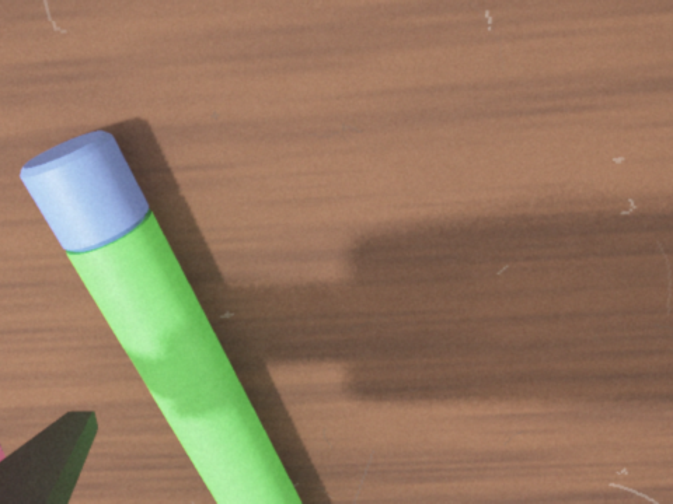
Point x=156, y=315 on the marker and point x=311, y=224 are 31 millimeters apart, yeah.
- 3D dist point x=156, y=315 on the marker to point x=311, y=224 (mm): 31
